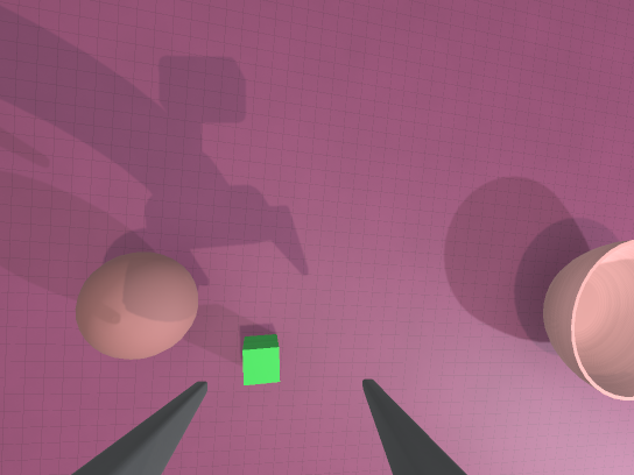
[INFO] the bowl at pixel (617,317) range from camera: 278 millimeters.
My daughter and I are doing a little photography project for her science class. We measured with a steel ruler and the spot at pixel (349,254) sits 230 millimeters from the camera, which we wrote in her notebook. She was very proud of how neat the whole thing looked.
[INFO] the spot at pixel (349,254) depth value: 230 millimeters.
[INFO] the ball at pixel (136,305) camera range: 137 millimeters.
